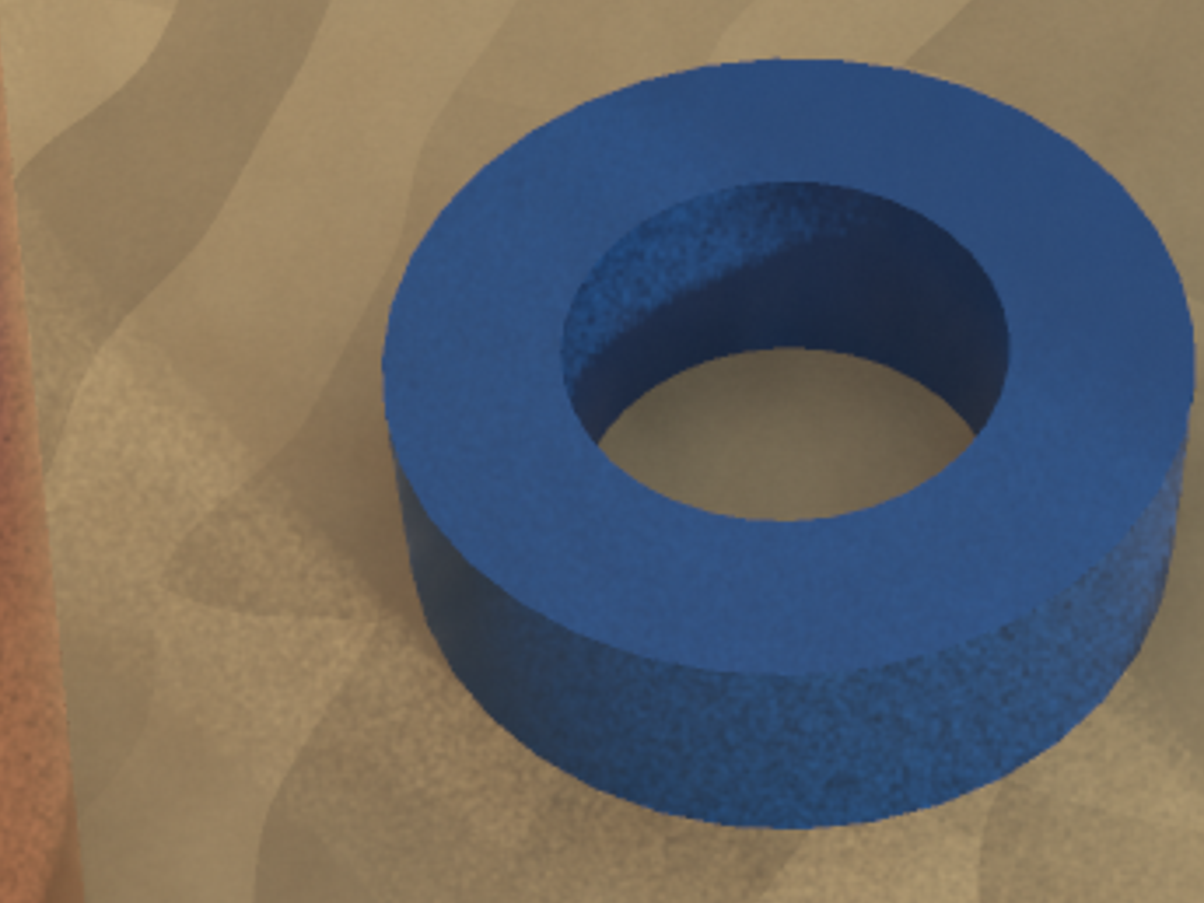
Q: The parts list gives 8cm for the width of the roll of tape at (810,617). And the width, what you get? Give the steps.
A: True size ≈ 8.0 cm (your figure)
Answer: 8.0 cm
